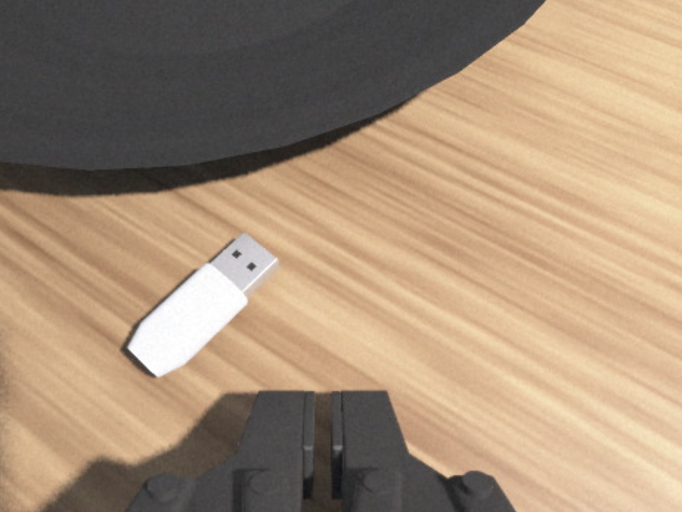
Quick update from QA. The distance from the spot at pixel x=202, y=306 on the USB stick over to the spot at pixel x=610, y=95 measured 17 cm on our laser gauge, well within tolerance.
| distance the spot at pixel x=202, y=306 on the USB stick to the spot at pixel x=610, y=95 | 17 cm |
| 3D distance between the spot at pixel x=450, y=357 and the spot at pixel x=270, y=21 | 16 cm |
